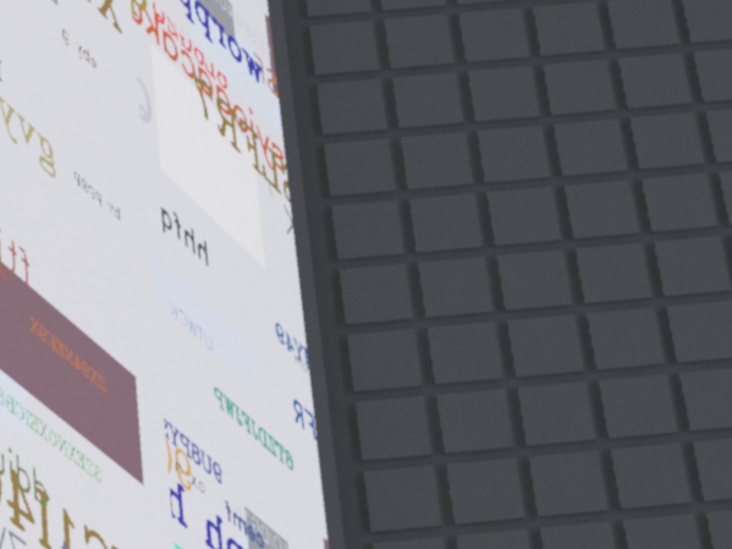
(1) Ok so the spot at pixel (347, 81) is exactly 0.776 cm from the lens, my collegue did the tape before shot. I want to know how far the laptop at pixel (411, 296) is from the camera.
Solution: 0.738 m
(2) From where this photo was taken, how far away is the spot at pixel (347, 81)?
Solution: I think there's been a mix-up: it looks like 0.776 m, not 0.776 cm.
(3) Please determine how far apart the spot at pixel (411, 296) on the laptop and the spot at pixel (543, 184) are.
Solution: 0.047 m
